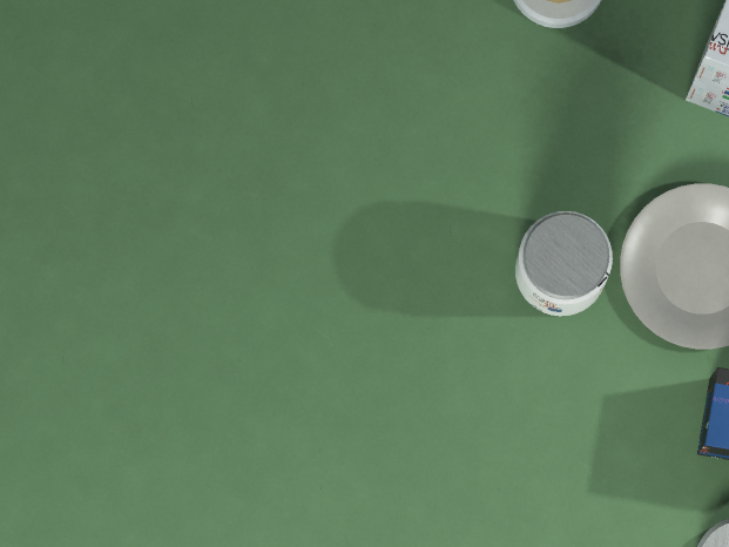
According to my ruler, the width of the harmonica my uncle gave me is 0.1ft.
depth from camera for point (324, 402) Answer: 18ft
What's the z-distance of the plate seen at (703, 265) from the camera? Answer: 18.1ft
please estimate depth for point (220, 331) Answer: 18.1ft
